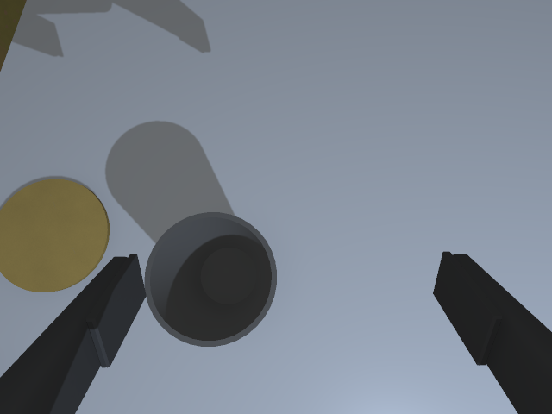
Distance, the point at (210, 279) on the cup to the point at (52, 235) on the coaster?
0.132 metres

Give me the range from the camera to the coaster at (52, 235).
0.276 metres

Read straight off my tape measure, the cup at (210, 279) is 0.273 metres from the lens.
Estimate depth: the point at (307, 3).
0.327 metres

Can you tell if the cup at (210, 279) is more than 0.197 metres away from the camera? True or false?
true

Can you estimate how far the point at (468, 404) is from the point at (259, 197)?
0.229 metres

